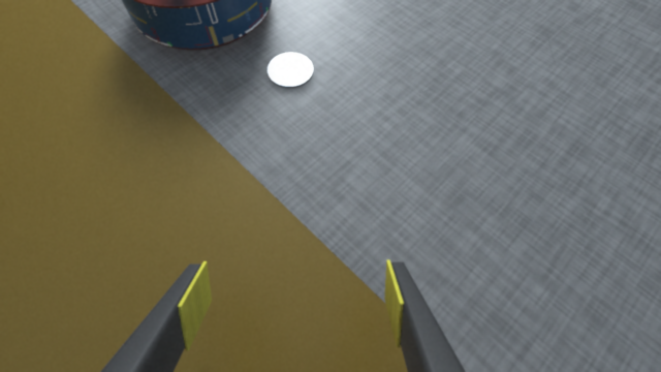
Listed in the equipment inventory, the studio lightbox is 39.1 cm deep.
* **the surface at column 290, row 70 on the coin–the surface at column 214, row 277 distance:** 11.6 cm
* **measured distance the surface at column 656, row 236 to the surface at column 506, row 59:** 11.5 cm
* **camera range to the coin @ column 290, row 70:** 20.2 cm
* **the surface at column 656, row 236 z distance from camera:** 16.1 cm
